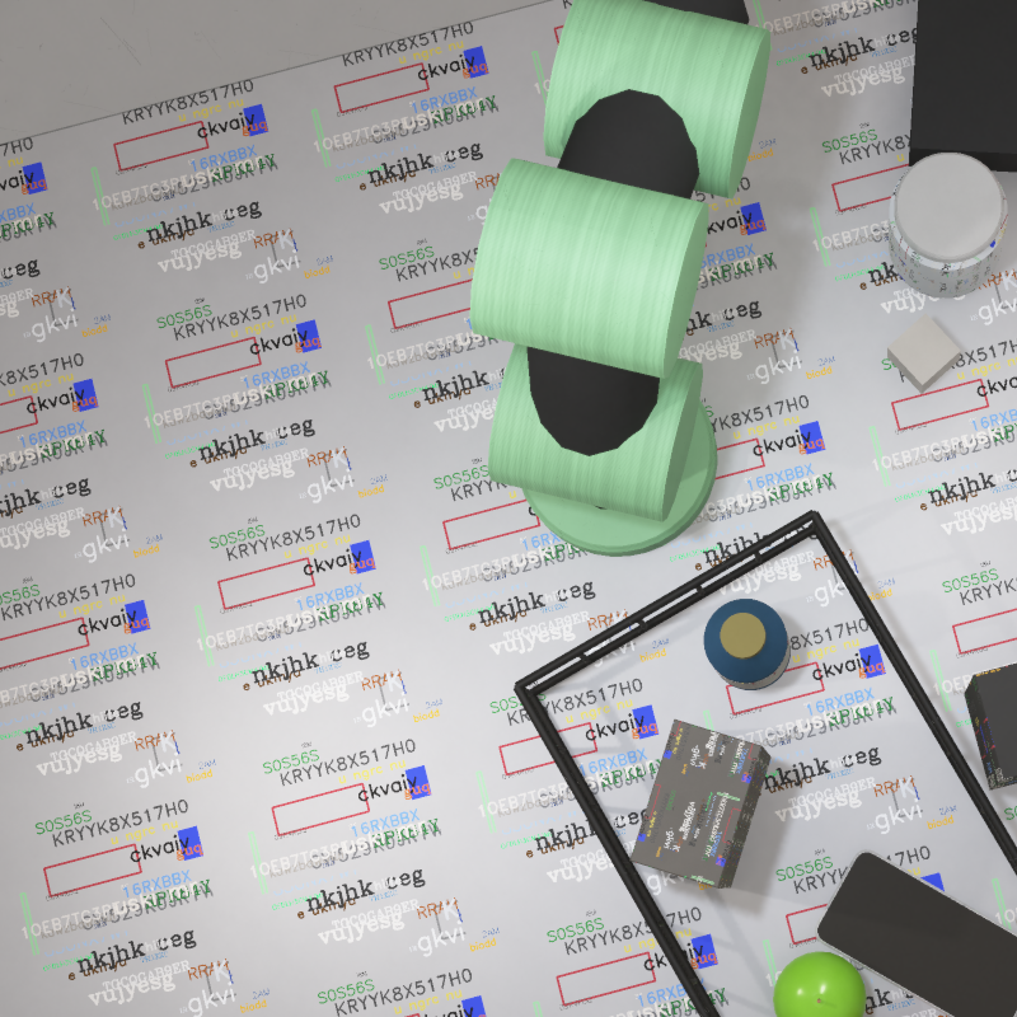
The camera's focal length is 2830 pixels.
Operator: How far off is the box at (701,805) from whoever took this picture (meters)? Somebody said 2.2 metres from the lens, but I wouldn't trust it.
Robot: 1.83
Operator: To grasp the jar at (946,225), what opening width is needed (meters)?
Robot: 0.08
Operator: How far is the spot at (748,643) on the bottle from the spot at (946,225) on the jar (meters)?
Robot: 0.31
